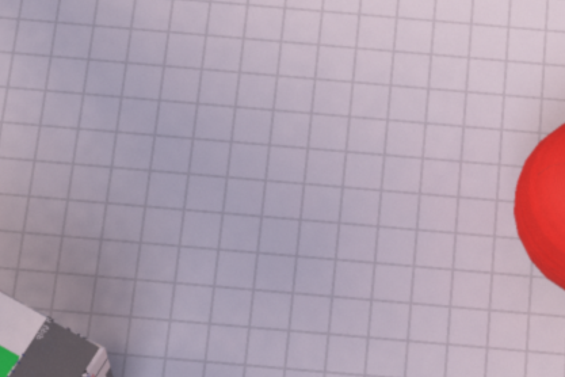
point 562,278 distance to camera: 70.4 cm
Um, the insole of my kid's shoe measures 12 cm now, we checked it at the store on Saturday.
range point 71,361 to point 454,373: 14.3 cm
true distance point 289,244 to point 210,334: 4.1 cm
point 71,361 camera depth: 64.6 cm
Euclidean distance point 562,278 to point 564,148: 4.2 cm
